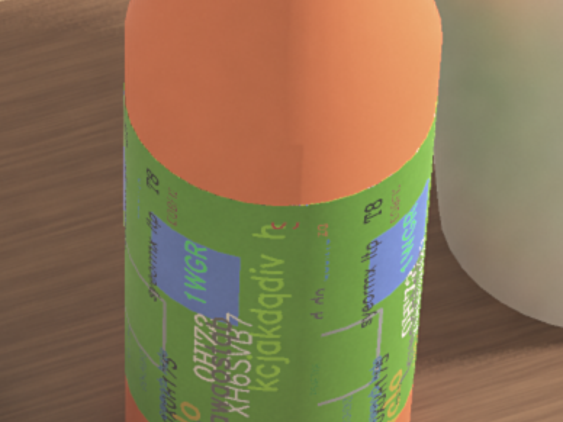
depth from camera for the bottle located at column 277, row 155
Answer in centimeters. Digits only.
53.4

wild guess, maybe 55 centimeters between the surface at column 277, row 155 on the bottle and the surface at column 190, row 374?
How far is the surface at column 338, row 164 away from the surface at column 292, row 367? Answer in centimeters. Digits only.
4.3

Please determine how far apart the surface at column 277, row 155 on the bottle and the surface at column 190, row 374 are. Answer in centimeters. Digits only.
5.3

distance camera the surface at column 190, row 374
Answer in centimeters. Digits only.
57.4

